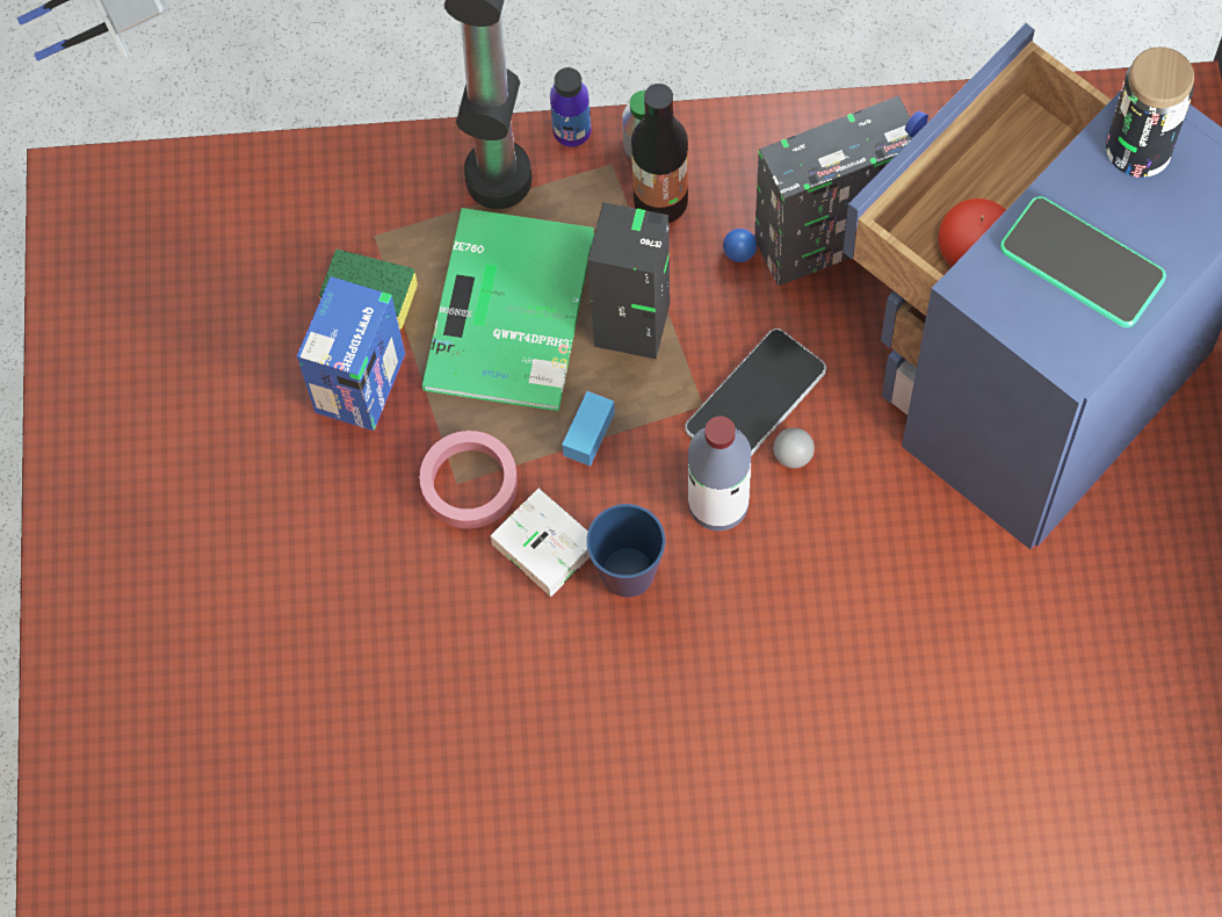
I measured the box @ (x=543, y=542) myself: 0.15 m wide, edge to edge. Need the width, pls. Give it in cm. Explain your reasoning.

Real size: about 15.0 cm (from the question)
There's nothing to calculate: the width is 15.0 cm.
